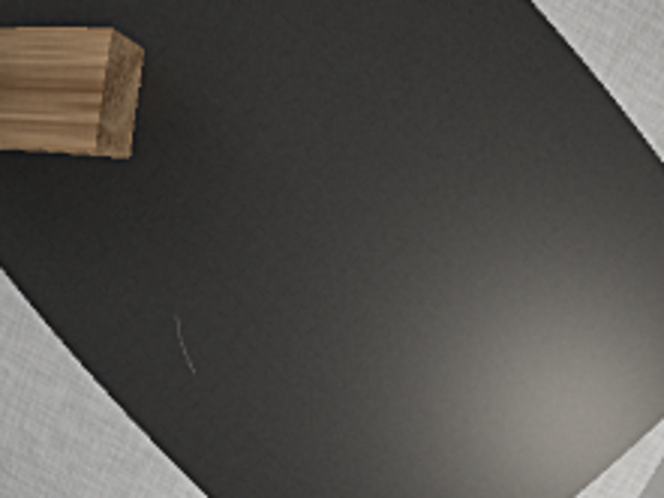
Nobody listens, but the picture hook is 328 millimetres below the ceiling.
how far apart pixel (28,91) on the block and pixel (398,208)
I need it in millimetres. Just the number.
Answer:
136
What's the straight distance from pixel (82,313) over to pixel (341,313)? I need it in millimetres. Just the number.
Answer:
100
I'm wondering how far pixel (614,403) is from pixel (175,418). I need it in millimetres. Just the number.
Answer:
172
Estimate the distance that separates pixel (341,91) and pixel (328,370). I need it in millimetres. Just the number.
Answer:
102
